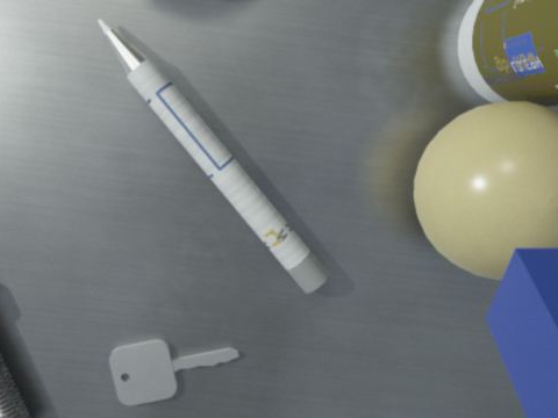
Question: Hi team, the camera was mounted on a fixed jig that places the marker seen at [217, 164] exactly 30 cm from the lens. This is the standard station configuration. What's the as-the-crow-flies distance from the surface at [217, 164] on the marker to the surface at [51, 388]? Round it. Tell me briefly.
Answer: 16 cm

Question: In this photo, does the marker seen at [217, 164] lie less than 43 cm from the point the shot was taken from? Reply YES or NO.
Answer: YES

